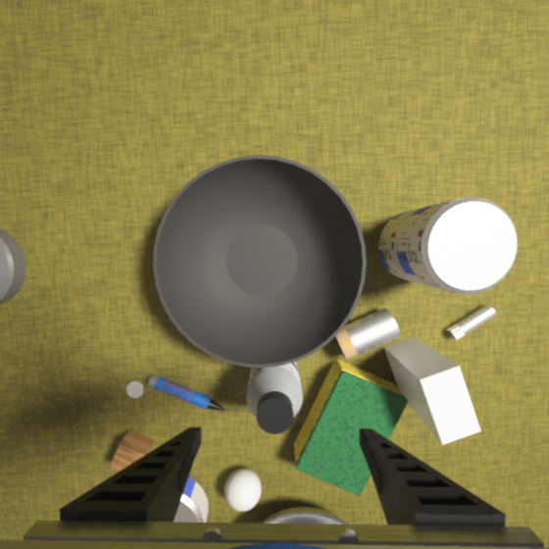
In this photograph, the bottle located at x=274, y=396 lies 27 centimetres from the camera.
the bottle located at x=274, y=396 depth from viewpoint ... 27 centimetres
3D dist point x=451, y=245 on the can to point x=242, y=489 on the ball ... 31.4 centimetres
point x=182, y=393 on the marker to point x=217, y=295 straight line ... 11.5 centimetres
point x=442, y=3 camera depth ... 34 centimetres
